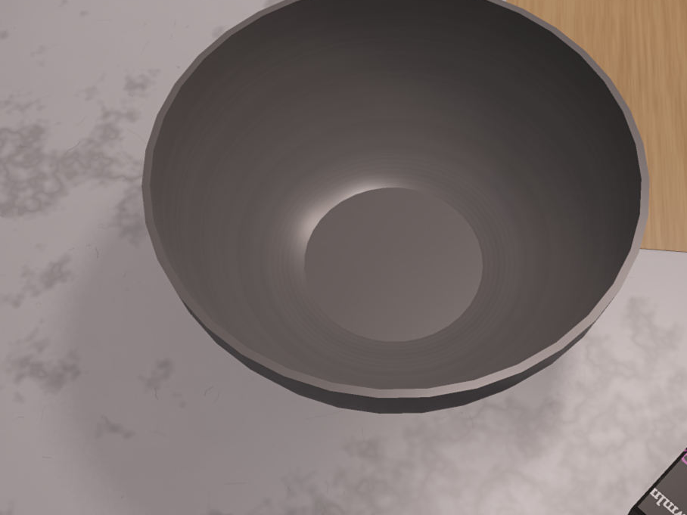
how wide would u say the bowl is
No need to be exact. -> 19cm
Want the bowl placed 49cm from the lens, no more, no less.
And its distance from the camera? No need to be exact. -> 51cm
